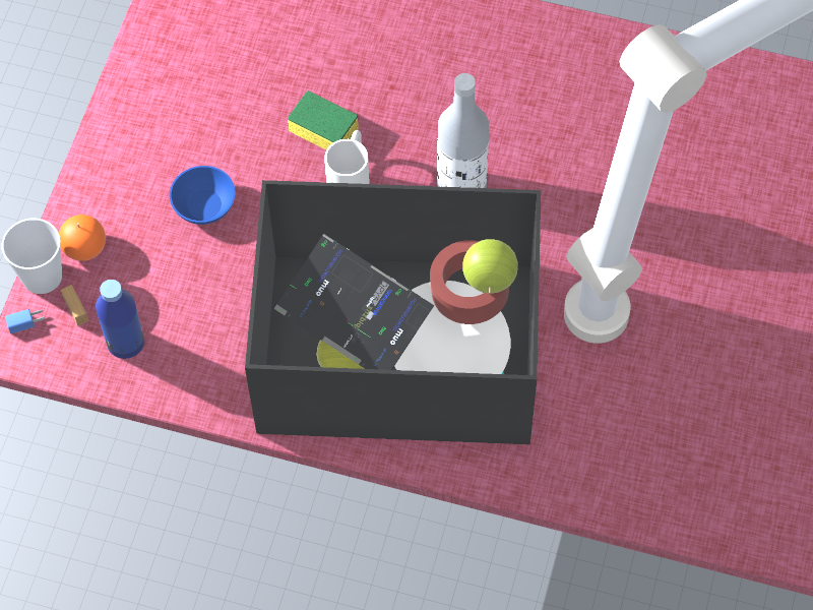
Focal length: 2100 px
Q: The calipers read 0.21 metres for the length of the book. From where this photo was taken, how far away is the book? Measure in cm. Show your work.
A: Physical size: about 21.0 cm (your figure)
Opposite edges: (299, 270), (409, 343)
Size in the image = sqrt((409 - 299)^2 + (343 - 270)^2) = 132 px
Depth = focal length * physical size / size in the image = 2100 * 21.0 / 132 = 334.1 cm
